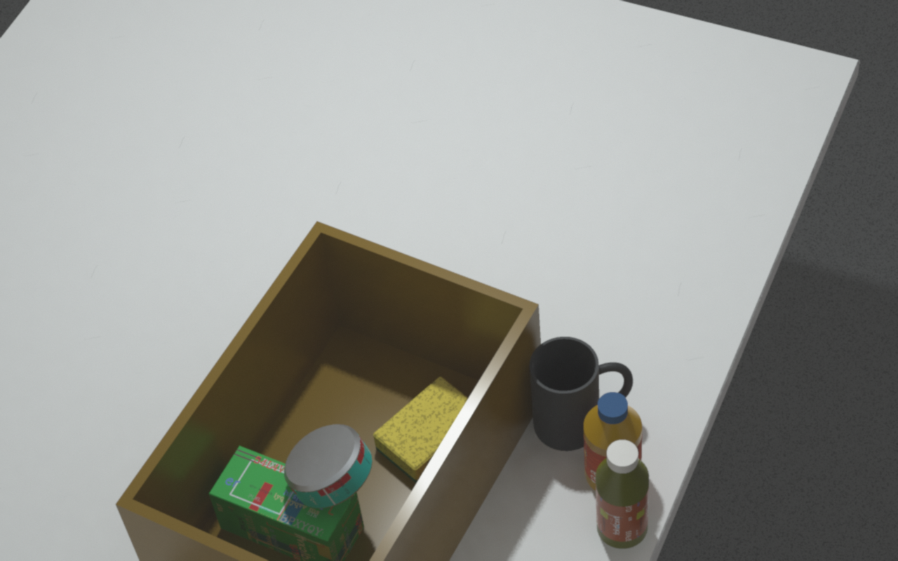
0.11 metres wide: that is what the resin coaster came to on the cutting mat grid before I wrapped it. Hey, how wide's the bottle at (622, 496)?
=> 0.05 metres.
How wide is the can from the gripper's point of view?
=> 0.08 metres.
